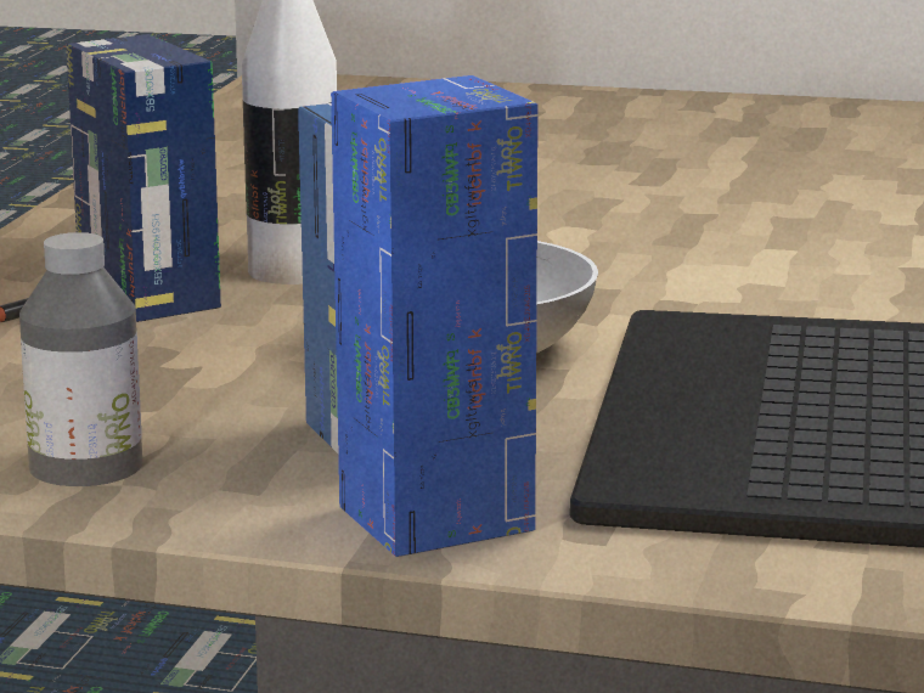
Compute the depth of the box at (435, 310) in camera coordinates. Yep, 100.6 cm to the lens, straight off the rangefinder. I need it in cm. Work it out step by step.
Depth = 100.6 cm, as given
Answer: 100.6 cm
